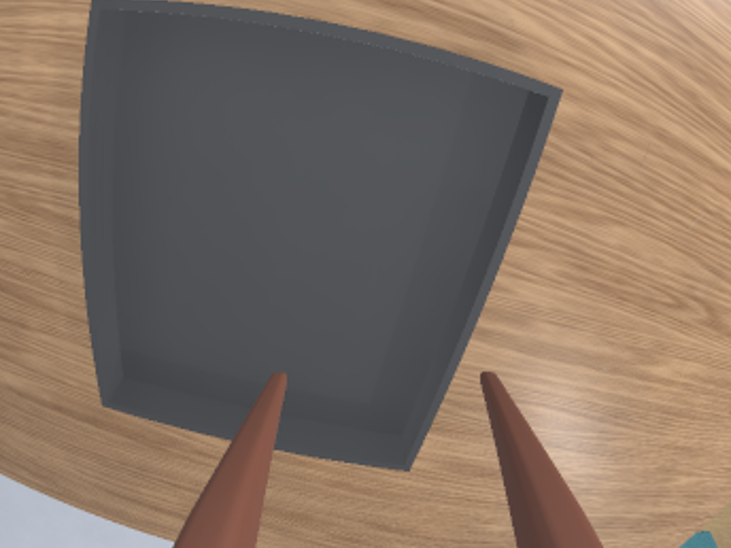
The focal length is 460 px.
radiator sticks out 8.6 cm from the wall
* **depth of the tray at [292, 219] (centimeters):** 22
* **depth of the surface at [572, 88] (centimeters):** 18.9
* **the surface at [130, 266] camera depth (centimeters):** 23.2
